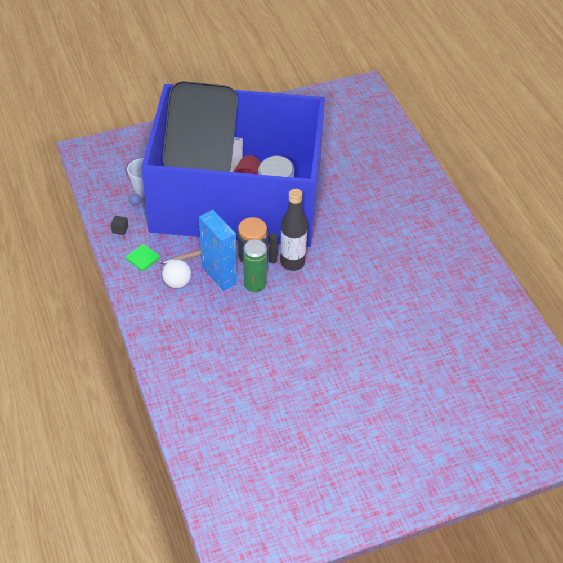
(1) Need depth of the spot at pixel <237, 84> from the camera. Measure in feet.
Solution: 12.7
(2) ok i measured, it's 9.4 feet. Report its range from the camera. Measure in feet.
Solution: 9.4
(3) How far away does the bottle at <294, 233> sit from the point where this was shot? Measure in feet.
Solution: 5.8
